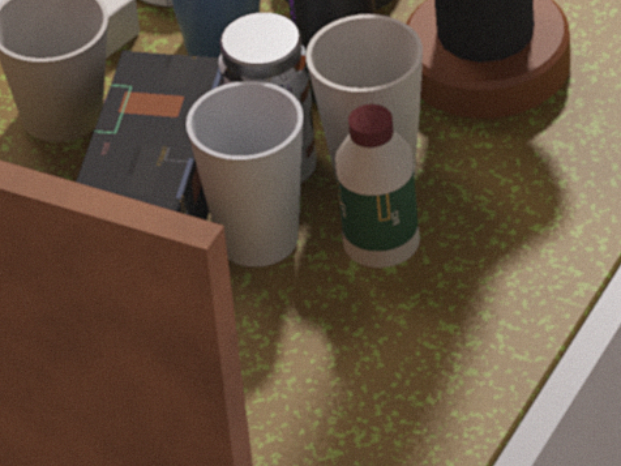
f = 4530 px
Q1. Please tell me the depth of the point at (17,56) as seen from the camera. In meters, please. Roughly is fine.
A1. Approximately 3.2 meters.

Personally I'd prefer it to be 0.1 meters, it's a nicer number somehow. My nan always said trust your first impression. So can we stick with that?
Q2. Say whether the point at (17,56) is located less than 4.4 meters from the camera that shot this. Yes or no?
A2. yes

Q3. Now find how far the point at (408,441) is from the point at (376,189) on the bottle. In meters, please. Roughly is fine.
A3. Around 0.2 meters.

